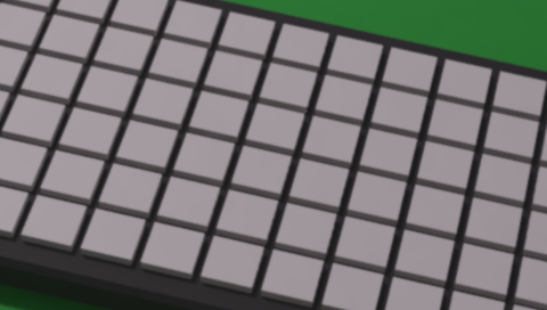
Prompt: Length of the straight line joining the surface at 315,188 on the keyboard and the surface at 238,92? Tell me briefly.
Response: Approximately 4.7 centimetres.

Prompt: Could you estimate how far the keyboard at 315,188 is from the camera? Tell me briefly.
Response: Depth: 57 centimetres.

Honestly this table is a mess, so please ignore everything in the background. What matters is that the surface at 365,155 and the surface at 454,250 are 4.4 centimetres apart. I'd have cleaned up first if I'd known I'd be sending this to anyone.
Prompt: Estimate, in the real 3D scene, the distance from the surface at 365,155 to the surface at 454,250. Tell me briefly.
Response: No need to estimate: it's 4.4 centimetres.

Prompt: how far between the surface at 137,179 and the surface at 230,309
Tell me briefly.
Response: Straight line: 5.5 centimetres.

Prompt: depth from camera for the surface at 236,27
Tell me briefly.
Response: That's 60.9 centimetres.

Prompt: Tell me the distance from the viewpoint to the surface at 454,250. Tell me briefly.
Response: Depth: 55.8 centimetres.

